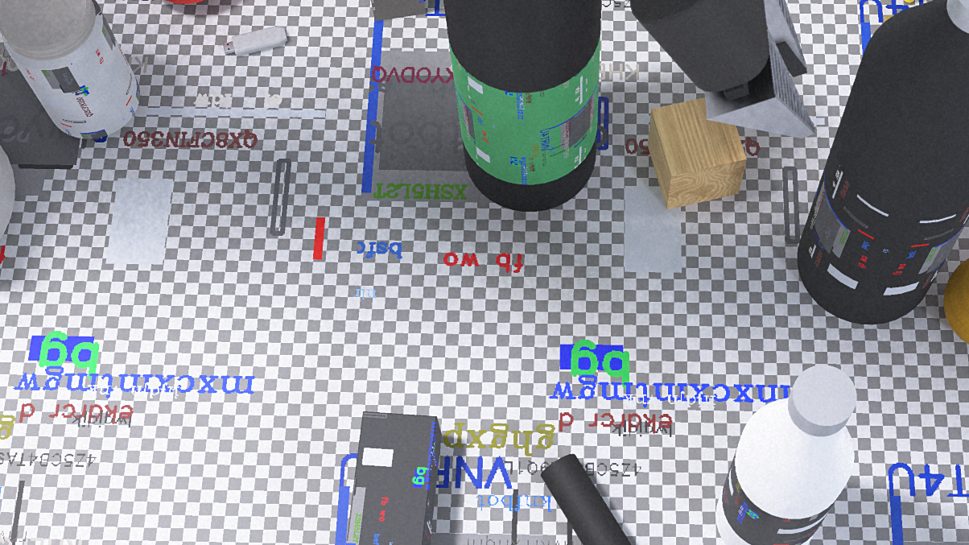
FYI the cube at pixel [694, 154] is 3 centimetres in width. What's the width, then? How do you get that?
Actual span = 3.0 cm (given)
No estimate is needed, so the answer is 3.0 cm.
